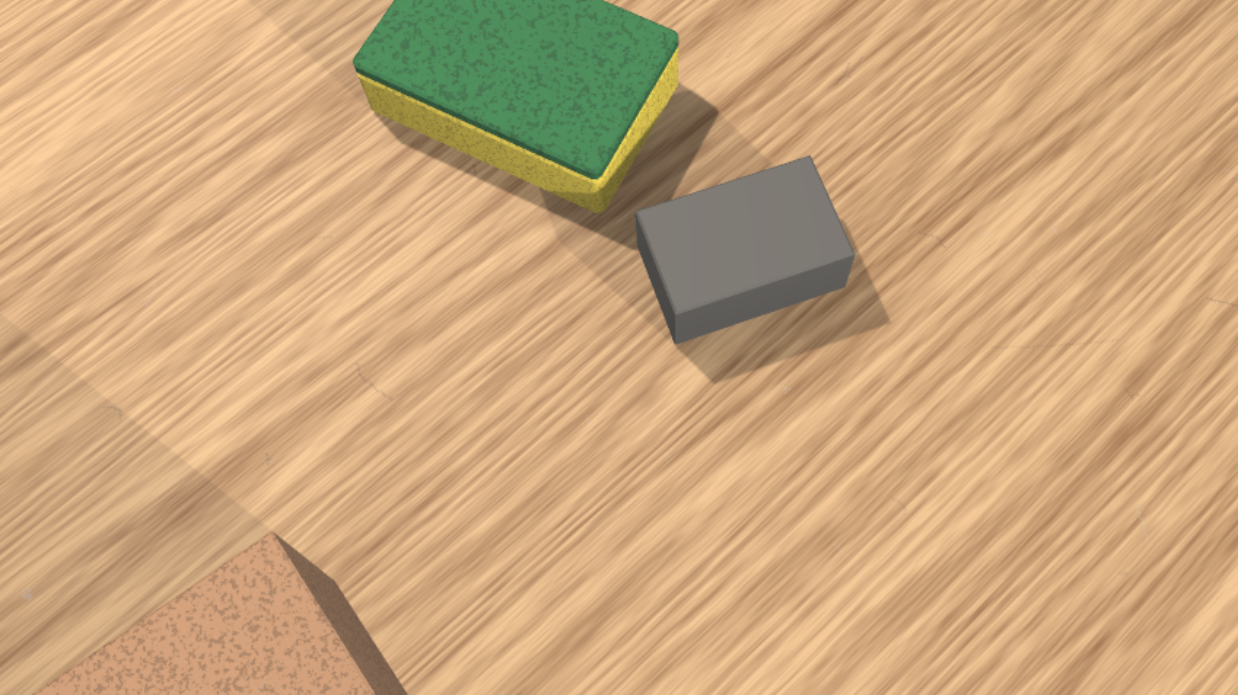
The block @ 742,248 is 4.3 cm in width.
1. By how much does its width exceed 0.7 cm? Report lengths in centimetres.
3.6 cm.
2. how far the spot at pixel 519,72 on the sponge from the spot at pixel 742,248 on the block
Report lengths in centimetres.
9.3 cm.
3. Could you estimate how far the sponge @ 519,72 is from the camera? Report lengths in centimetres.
43.4 cm.
